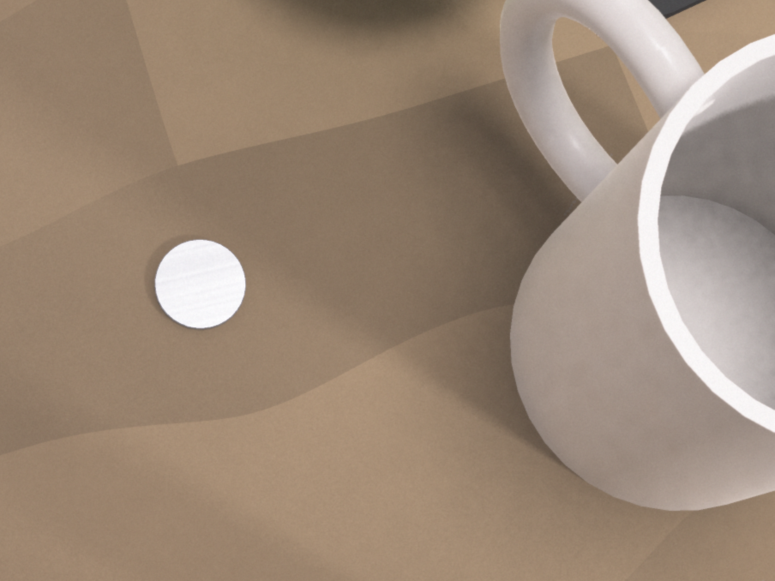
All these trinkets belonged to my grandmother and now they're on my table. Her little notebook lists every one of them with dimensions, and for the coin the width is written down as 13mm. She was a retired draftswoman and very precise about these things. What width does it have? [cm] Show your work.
Physical size = 1.3 cm (as stated)
Answer: 1.3 cm
